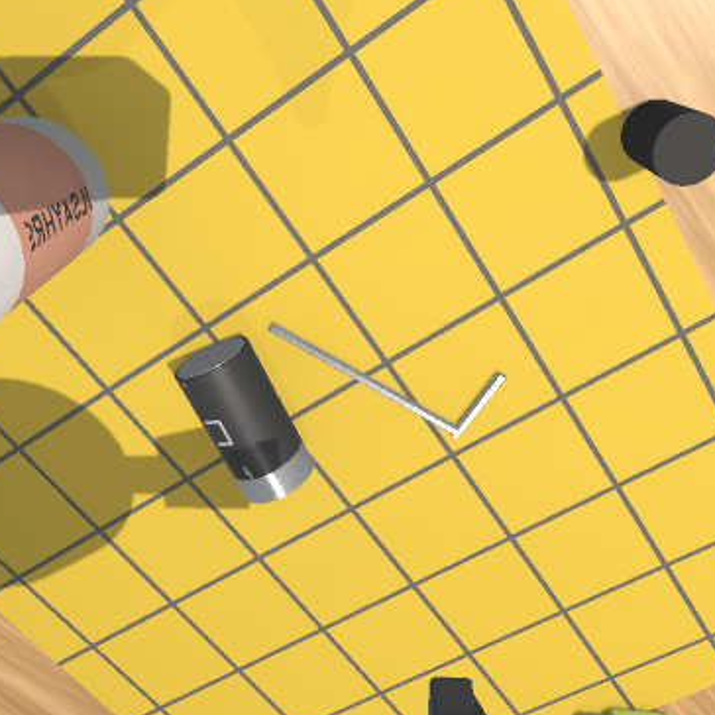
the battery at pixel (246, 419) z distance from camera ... 23.4 cm
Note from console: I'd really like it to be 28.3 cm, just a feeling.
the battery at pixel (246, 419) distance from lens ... 23.4 cm
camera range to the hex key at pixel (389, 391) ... 25.4 cm
